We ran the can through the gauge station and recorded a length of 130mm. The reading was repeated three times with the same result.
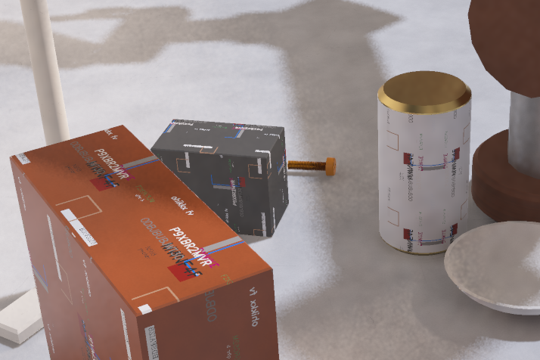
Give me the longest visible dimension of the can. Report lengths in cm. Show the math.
Actual span = 13.0 cm, as given
So the length is 13.0 cm.
